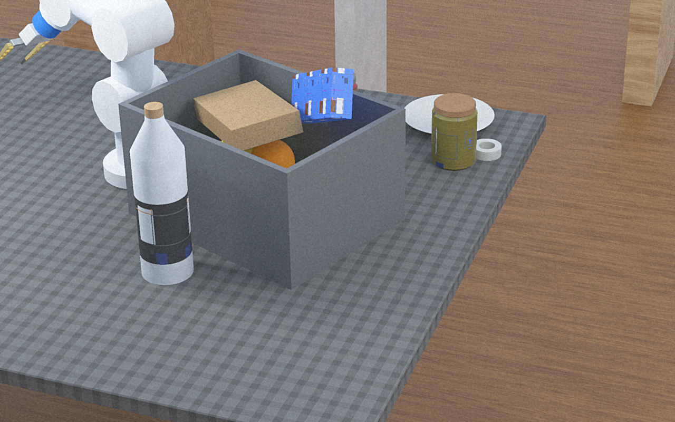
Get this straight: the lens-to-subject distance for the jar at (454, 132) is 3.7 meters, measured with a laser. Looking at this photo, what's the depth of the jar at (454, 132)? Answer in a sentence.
Relative to the camera, the jar at (454, 132) sits at a depth of 3.7 meters.
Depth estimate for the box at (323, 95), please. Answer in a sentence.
The camera sees the box at (323, 95) at a depth of 3.36 meters.
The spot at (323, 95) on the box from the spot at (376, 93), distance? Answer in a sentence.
Between the spot at (323, 95) on the box and the spot at (376, 93), the distance is 0.81 meters.
